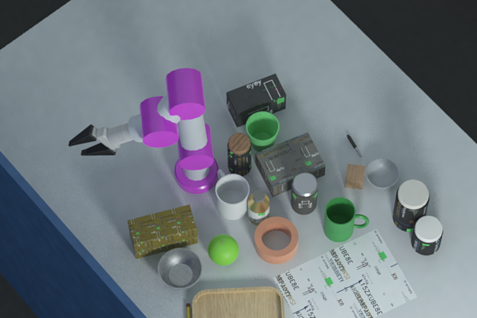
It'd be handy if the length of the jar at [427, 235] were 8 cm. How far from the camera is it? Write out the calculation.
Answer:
Physical size ≈ 10.7 cm
Edges: (423, 255), (431, 215)
Size in pixels = √((431 - 423)² + (255 - 215)²) = 41 px
Focal length ≈ 1750 px
Depth = focal length × physical size / size in pixels = 1750 × 10.7 / 41 = 456.7 cm
